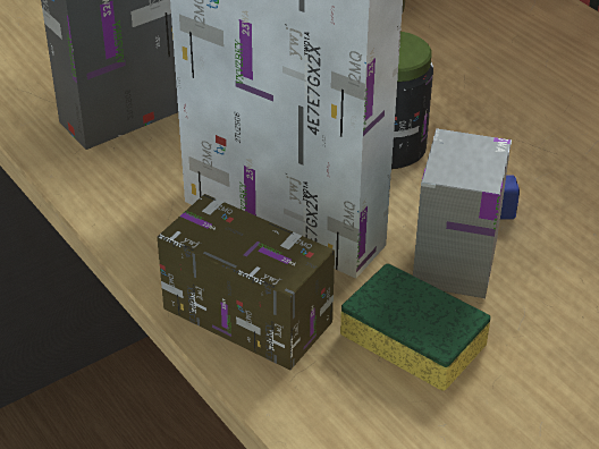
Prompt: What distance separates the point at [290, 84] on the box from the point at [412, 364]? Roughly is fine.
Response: Between the point at [290, 84] on the box and the point at [412, 364], the distance is 25 centimetres.

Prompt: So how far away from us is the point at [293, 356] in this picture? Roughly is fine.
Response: Along the camera's viewing axis, the point at [293, 356] is 102 centimetres out.

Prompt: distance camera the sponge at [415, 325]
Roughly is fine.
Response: The camera is separated from the sponge at [415, 325] by 101 centimetres.

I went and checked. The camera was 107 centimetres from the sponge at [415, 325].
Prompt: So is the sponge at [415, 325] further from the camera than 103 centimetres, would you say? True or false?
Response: true

